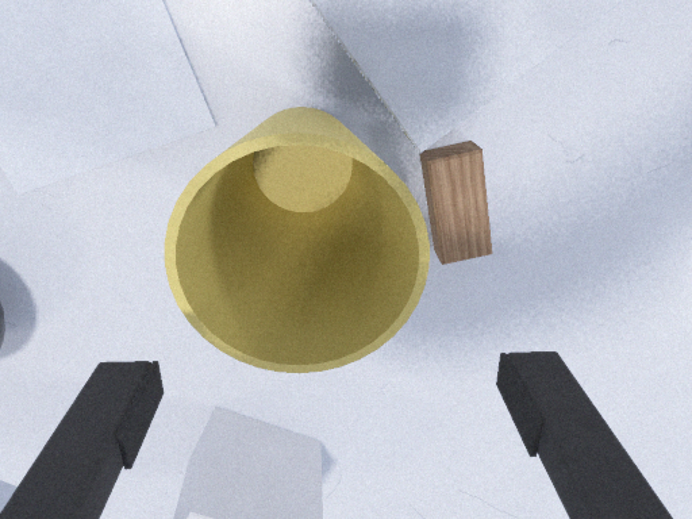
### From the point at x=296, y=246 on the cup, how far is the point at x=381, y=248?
Approx. 2 in.

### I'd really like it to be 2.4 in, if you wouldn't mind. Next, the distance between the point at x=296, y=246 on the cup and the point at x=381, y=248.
Approx. 2 in.

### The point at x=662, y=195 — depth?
Approx. 10.4 in.

